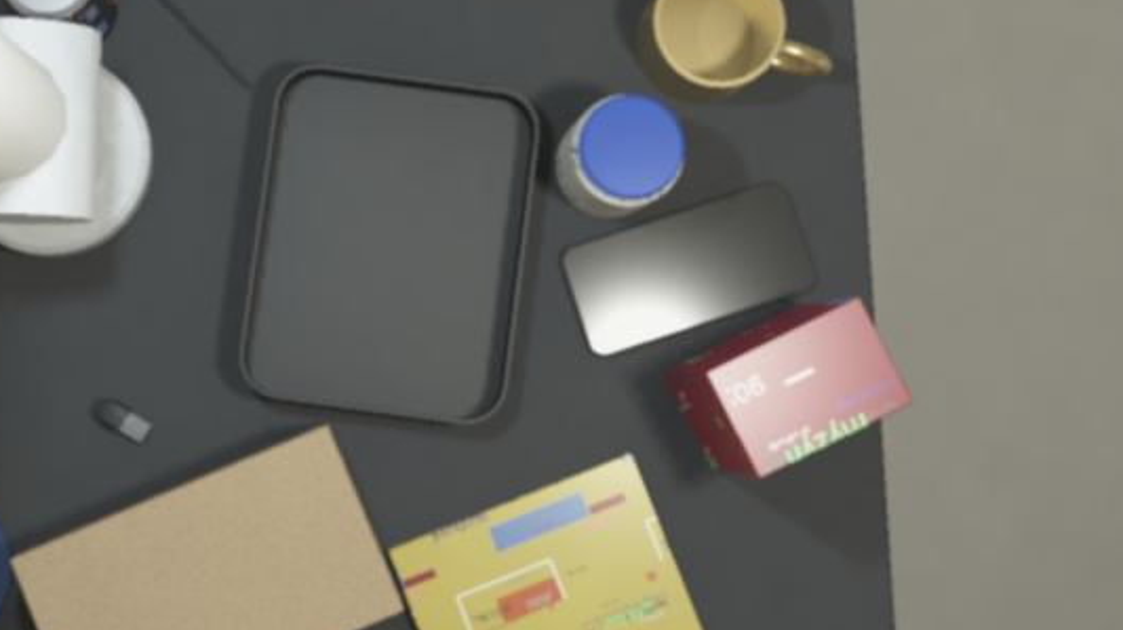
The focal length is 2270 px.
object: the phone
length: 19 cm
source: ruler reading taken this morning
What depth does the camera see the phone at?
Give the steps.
True size = 19.0 cm, as given
Edges: (573, 306), (800, 232)
Size in pixels = sqrt((800 - 573)^2 + (306 - 232)^2) = 239 px
Distance from the camera = focal length * true size / size in pixels = 2270 * 19.0 / 239 = 180.5 cm
